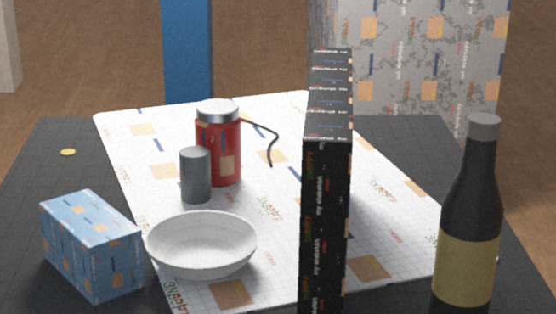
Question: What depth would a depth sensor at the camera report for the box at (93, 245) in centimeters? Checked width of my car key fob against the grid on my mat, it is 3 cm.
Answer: 83.1 cm

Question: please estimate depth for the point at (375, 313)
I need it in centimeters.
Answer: 85.4 cm

